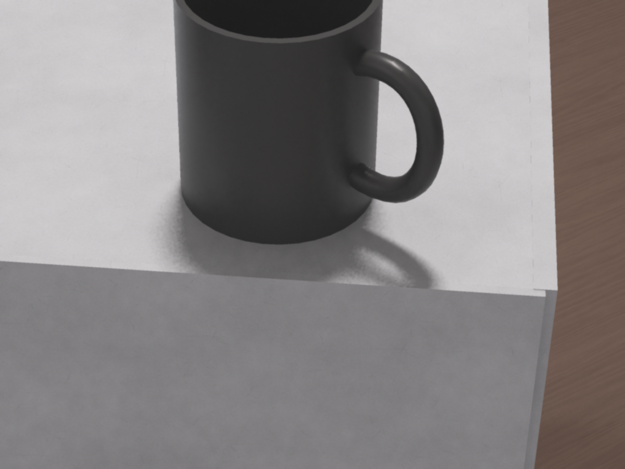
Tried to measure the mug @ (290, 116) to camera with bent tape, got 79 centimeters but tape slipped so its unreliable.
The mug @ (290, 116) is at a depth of 64 centimeters.
